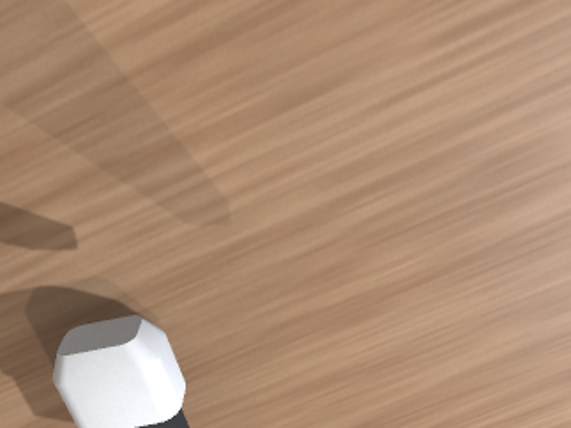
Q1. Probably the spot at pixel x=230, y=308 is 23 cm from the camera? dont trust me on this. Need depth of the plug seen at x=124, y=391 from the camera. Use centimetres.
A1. The plug seen at x=124, y=391 has a depth from the camera of 14.9 cm.

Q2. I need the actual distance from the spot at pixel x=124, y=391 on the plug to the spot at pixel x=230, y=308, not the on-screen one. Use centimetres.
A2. The spot at pixel x=124, y=391 on the plug and the spot at pixel x=230, y=308 are 2.9 cm apart.

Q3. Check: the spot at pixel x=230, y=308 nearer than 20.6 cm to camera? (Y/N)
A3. Y

